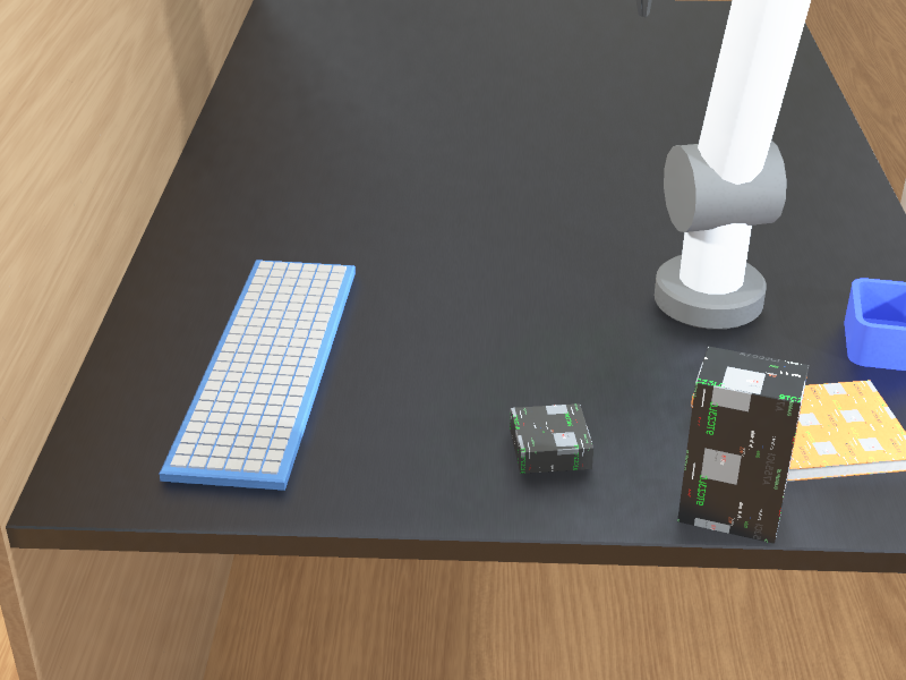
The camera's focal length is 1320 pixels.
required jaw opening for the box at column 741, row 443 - 10 cm
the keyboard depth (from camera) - 148 cm
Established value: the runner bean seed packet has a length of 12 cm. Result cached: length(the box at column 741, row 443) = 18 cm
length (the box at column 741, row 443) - 18 cm
